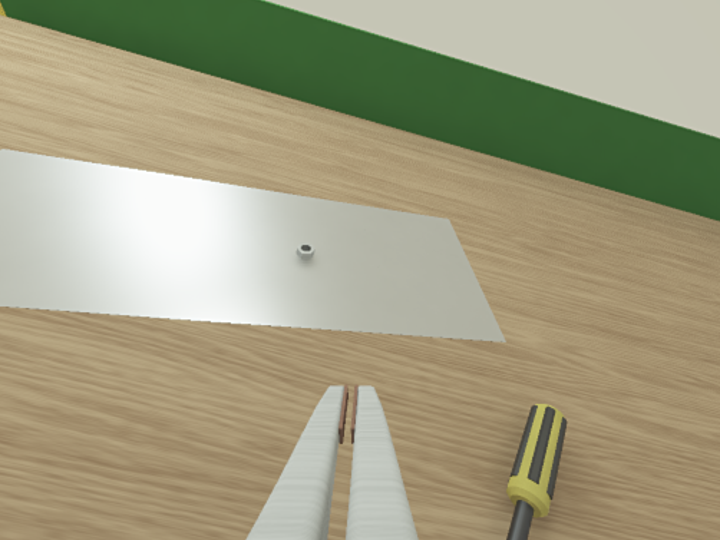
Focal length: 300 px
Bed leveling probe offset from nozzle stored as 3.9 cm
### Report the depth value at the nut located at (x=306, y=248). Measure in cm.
about 31.5 cm

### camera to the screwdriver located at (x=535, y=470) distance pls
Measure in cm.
about 18.7 cm

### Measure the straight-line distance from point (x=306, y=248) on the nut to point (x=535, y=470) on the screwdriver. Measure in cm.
about 25.5 cm

